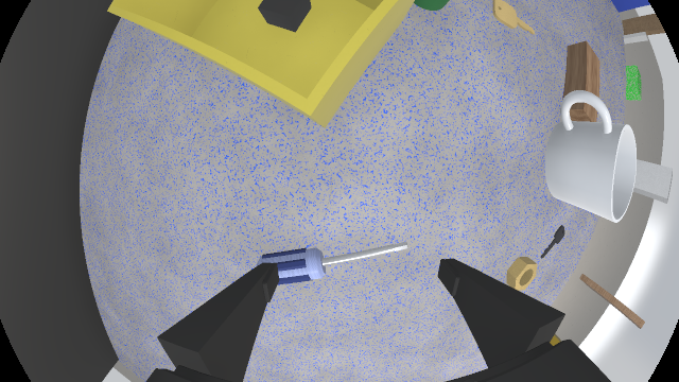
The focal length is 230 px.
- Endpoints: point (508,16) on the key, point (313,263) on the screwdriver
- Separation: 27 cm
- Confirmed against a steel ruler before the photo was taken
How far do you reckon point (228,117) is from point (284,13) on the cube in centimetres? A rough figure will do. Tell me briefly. 8 cm
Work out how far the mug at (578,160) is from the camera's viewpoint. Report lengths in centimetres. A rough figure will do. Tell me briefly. 11 cm from the camera.
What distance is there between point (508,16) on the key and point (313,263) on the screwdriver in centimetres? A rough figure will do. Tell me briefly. Straight line: 27 cm.
